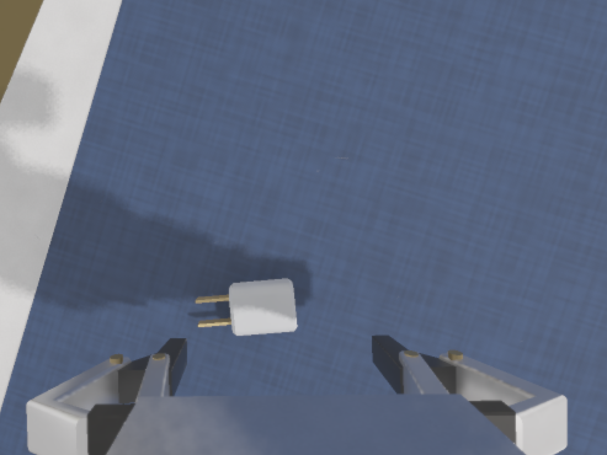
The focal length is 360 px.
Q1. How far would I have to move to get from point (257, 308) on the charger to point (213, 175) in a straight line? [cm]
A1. It comes to 7.5cm.

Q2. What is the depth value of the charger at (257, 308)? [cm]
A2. Maybe 18.3cm.

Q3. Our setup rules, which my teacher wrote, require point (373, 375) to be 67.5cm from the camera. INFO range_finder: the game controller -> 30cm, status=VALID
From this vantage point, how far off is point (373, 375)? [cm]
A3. It's roughly 21.2cm from the lens.

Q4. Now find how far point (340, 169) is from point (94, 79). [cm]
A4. Looks like 14.6cm.

